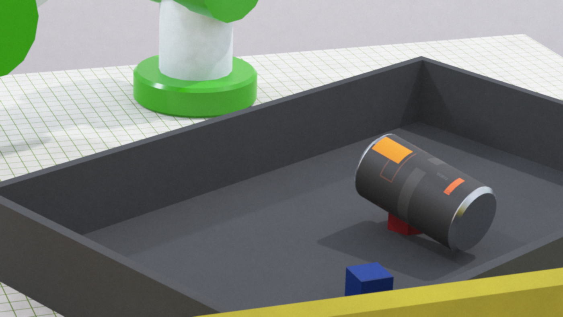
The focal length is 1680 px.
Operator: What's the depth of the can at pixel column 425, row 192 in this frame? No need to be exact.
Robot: 151 cm
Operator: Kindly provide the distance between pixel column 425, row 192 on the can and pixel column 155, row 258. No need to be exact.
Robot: 25 cm
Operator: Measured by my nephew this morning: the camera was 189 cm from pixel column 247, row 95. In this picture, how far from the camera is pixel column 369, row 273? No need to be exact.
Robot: 143 cm
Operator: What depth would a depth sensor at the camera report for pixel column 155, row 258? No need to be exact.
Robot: 151 cm
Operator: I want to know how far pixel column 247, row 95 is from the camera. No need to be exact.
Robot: 189 cm
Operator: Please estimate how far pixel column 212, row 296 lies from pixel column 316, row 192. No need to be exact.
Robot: 26 cm
